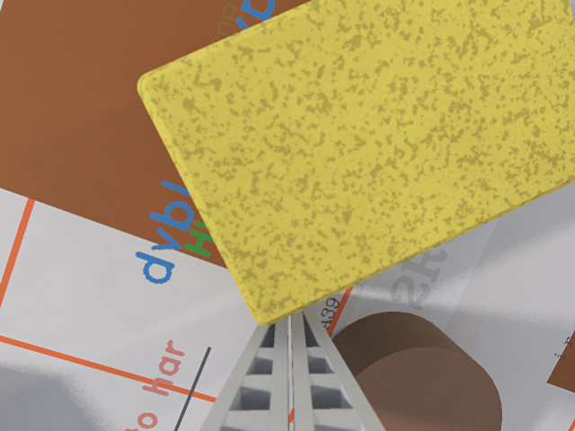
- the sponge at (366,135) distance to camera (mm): 68
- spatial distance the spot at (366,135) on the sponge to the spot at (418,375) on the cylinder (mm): 69
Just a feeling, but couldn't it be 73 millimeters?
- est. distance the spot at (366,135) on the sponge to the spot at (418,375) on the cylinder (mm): 69
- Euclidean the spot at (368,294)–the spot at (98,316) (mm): 86
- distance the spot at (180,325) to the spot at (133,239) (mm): 31
